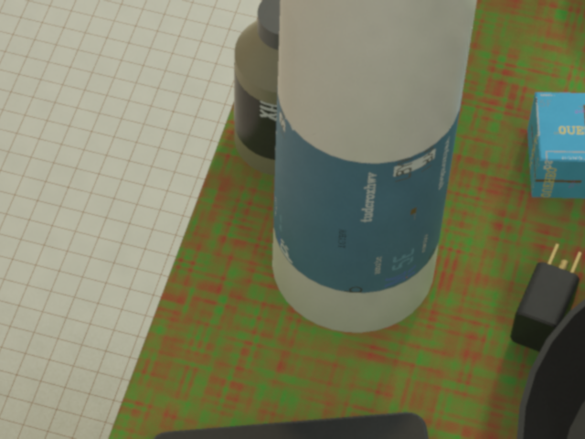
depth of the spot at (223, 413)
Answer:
approx. 40.5 in
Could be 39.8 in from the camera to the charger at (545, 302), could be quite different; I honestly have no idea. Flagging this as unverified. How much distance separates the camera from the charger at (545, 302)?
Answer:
approx. 40.7 in
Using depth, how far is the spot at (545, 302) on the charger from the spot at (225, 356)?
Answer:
approx. 6.7 in
